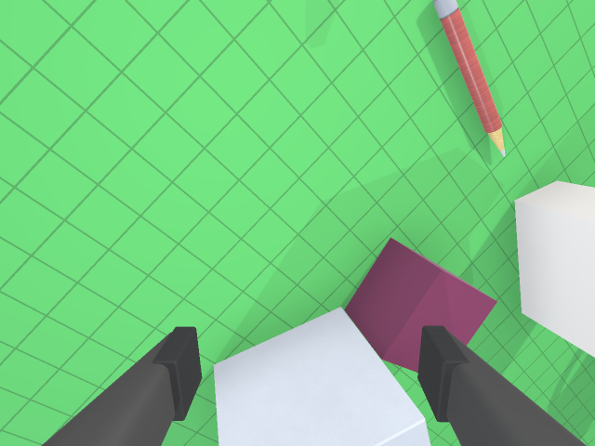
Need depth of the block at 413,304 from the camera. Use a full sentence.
Relative to the camera, the block at 413,304 sits at a depth of 19.3 cm.
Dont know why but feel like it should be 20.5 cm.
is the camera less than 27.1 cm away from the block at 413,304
Yes.
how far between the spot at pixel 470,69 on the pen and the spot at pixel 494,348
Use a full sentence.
The straight-line distance between the spot at pixel 470,69 on the pen and the spot at pixel 494,348 is 24.7 cm.
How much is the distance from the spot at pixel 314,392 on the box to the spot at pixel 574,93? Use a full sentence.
The spot at pixel 314,392 on the box and the spot at pixel 574,93 are 27.8 cm apart.
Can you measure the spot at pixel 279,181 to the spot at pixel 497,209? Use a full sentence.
The direct distance between the spot at pixel 279,181 and the spot at pixel 497,209 works out to 17.6 cm.
